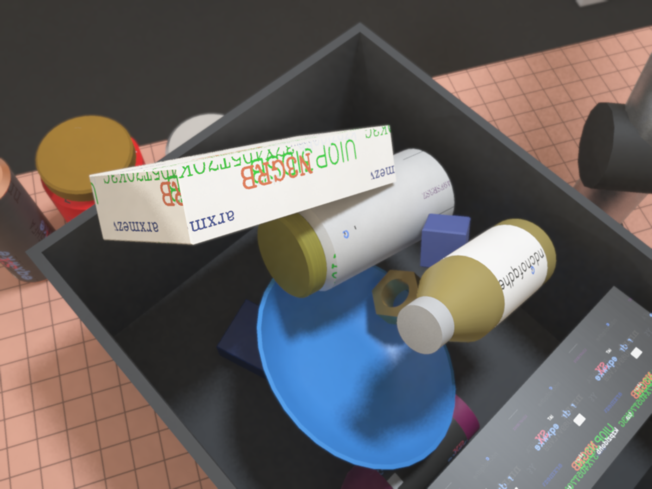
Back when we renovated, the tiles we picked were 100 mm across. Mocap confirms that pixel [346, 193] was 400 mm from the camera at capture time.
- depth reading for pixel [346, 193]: 400 mm
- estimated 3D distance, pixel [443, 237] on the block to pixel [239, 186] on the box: 158 mm
